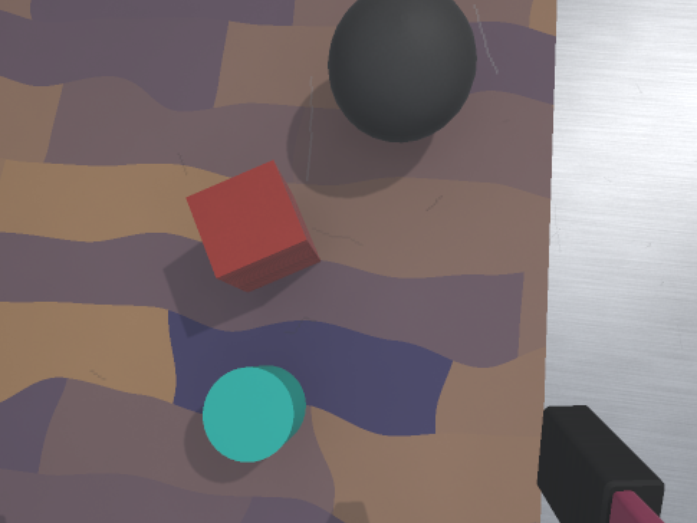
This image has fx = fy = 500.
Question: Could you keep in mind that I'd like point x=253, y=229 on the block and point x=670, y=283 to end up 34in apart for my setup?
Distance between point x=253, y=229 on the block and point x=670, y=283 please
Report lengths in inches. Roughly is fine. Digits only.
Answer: 5

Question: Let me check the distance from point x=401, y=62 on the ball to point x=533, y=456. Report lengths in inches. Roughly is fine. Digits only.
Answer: 5

